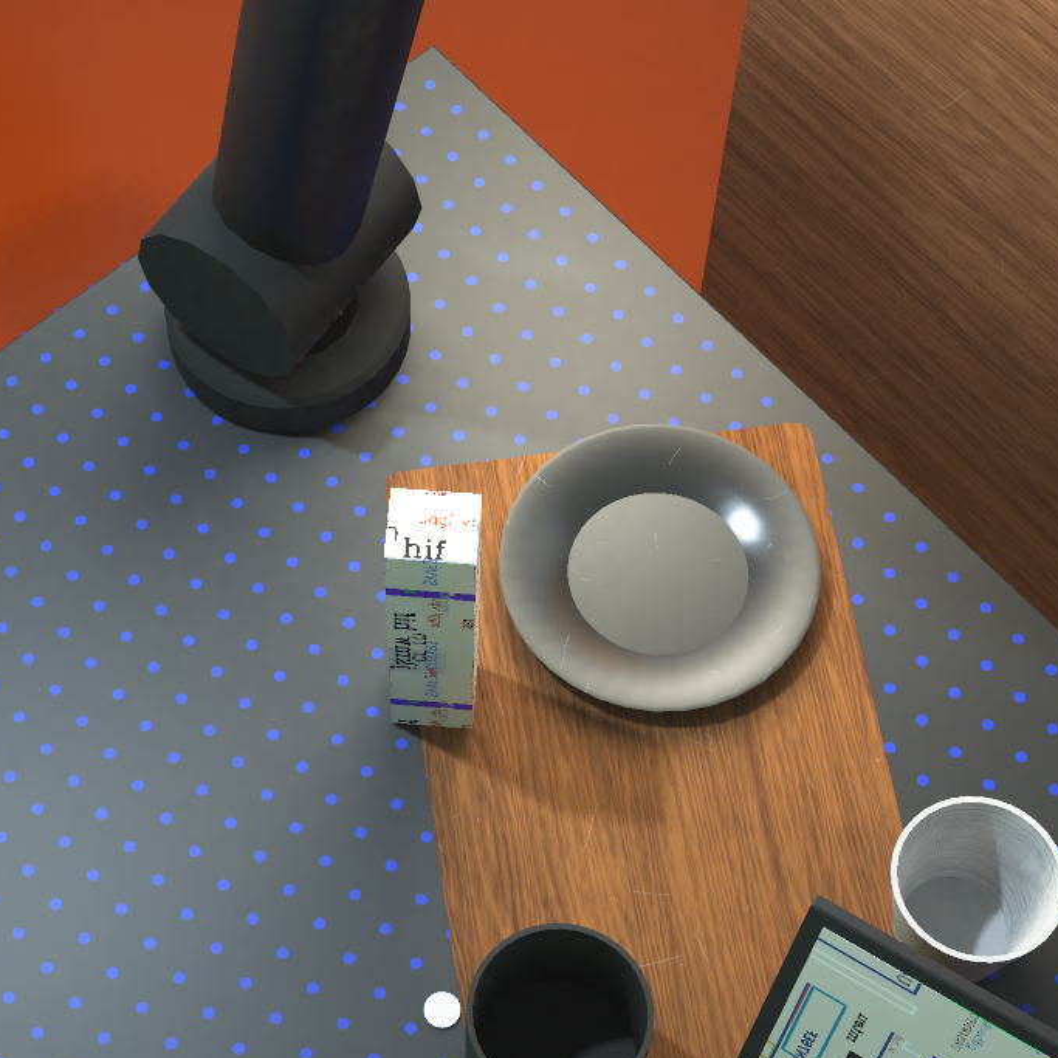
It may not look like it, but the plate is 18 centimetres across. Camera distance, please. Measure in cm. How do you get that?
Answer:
Real size = 18.0 cm (as stated)
Edge pixels: (499, 567), (820, 567)
Size in pixels = 820 - 499 = 321 px
Focal length ≈ 2640 px
Depth = focal length * real size / size in pixels = 2640 * 18.0 / 321 = 148.0 cm
